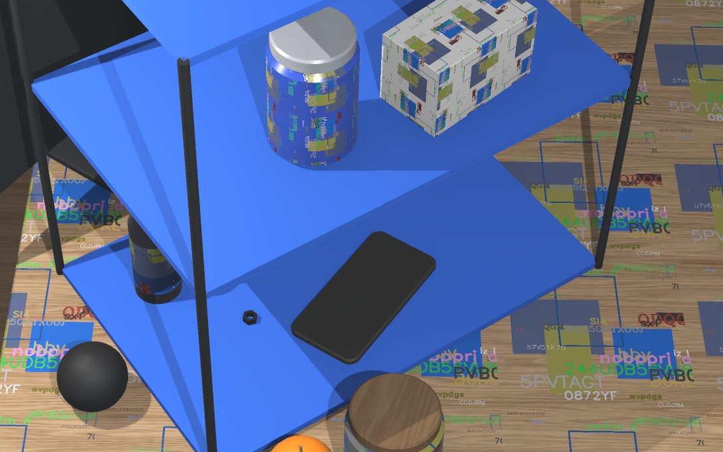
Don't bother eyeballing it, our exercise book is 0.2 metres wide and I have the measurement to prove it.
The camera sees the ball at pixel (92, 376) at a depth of 1.6 metres.
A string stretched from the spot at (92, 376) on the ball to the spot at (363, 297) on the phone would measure 0.3 metres.
